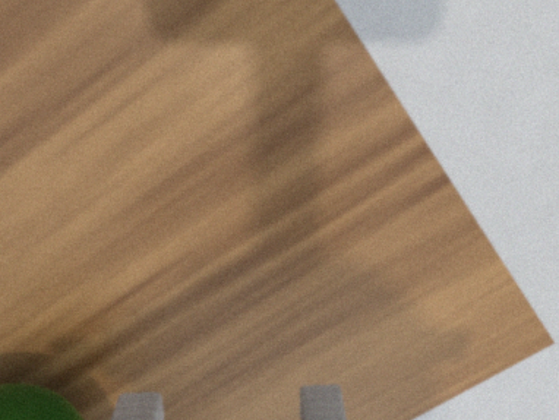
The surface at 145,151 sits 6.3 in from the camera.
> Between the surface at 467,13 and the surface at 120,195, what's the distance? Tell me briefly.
4.4 in
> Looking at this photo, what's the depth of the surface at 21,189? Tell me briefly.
It's 6.5 in away.
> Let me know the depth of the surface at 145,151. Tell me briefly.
6.3 in.
